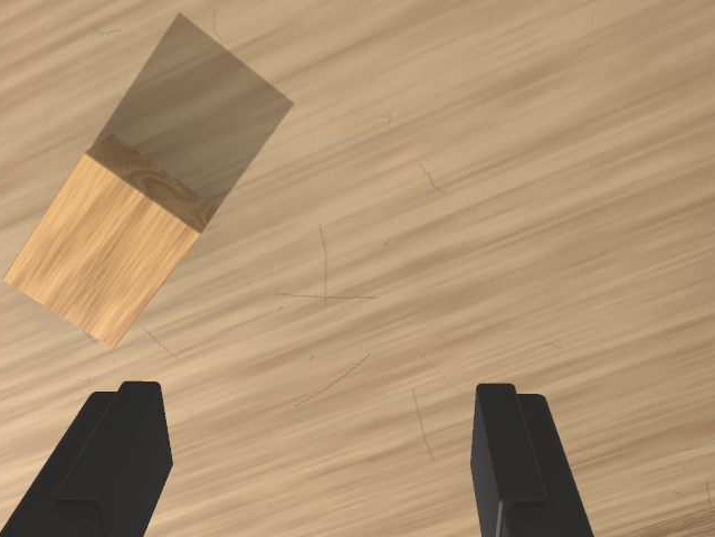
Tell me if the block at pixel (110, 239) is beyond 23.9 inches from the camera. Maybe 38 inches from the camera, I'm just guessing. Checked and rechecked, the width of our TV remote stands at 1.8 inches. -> no
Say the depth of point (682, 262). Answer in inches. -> approx. 10.6 inches
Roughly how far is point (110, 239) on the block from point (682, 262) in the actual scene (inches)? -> approx. 8.6 inches
